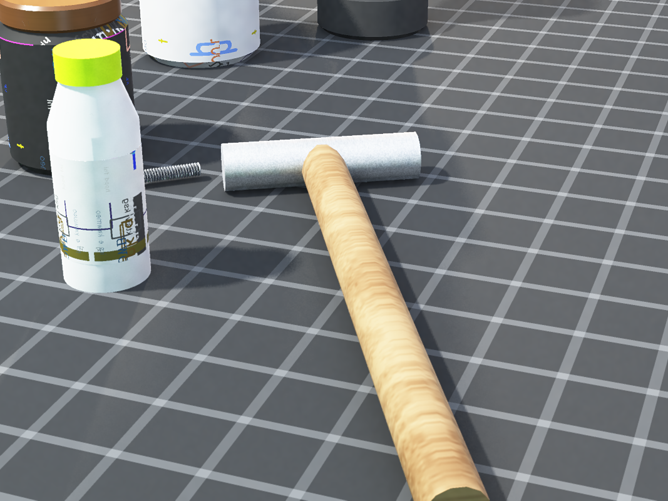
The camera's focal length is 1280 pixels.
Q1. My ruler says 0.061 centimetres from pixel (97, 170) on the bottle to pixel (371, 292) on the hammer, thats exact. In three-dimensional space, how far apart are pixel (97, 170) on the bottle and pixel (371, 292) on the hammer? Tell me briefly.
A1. About 13.8 centimetres, going by the photo. Is 0.061 centimetres a typo?

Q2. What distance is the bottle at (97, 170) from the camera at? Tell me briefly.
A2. It's about 58.4 centimetres away.

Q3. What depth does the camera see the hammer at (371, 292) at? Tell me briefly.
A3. Looks like 55.8 centimetres.

